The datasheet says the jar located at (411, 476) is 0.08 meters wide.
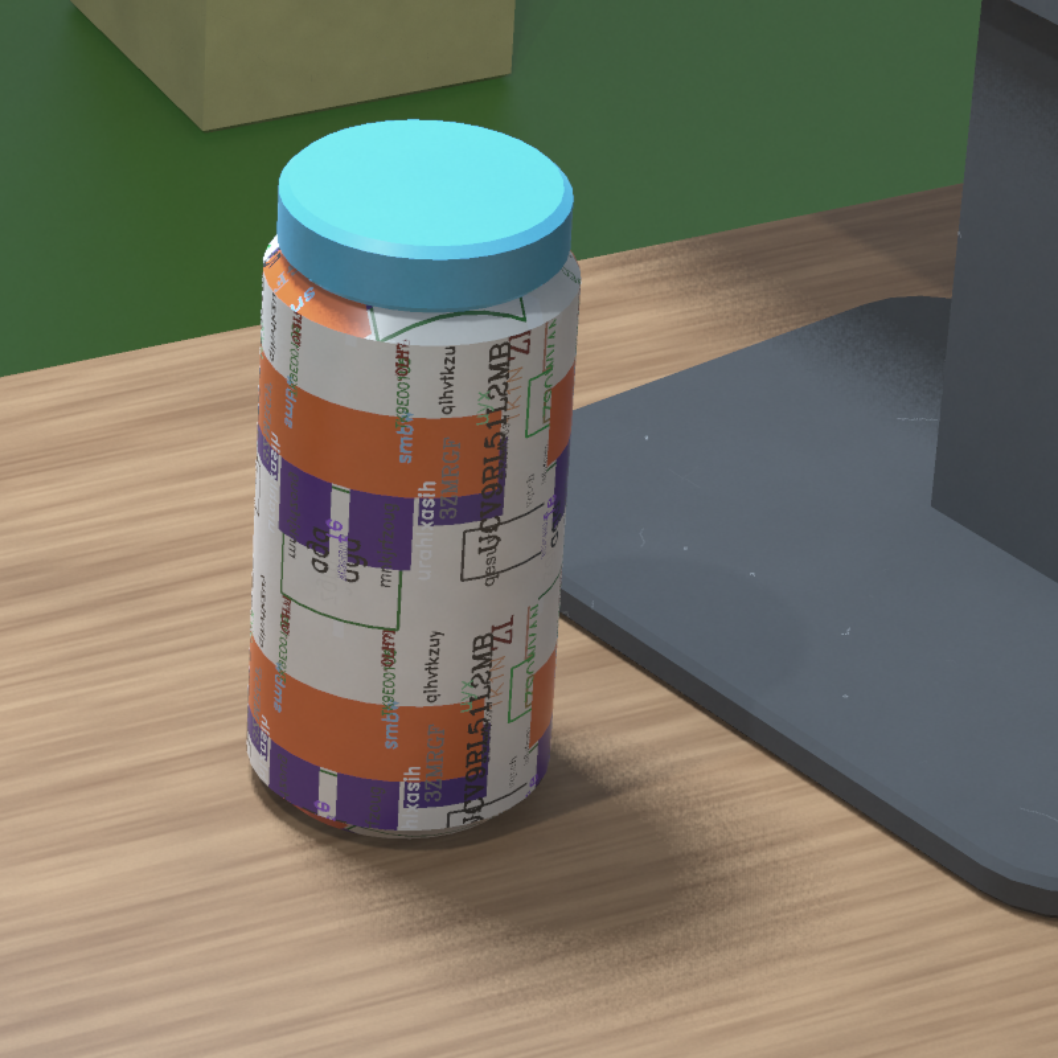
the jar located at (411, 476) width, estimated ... 0.08 meters.
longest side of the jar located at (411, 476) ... 0.19 meters.
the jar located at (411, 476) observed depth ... 1.53 meters.
